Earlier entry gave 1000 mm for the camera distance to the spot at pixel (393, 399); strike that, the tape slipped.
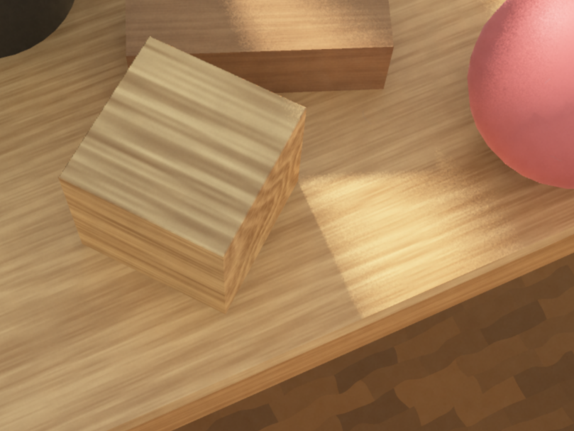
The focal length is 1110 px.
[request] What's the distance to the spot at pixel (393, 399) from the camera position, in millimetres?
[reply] 1214
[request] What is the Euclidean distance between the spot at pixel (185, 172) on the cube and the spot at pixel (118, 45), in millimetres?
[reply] 92
